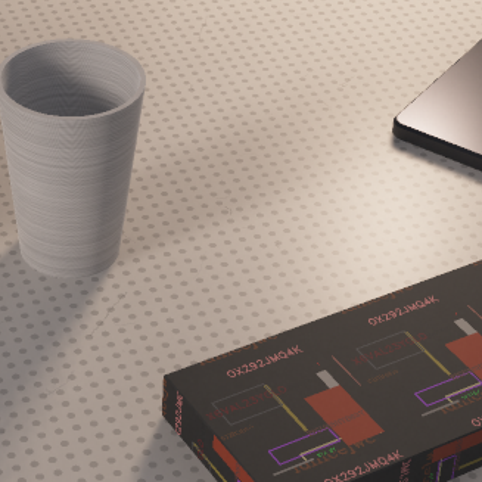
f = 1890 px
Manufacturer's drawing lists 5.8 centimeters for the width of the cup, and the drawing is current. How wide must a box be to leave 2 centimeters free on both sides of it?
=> 9.8 centimeters
